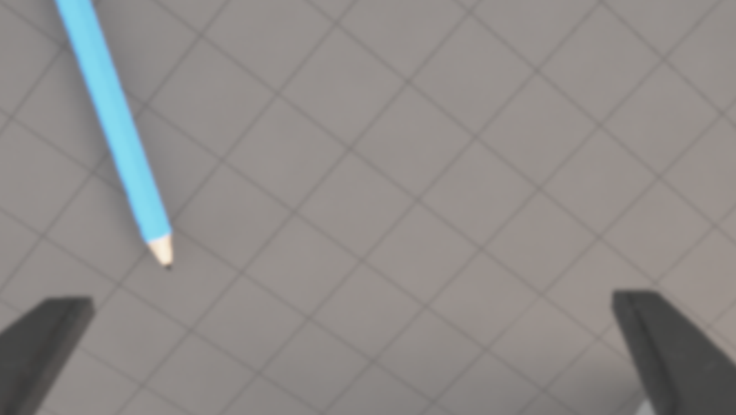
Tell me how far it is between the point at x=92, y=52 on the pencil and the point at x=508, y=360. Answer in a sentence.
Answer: My estimate is 15.4 cm.
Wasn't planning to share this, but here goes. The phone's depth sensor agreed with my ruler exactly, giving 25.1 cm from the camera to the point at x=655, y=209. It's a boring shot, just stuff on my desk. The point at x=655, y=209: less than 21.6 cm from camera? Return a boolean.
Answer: False
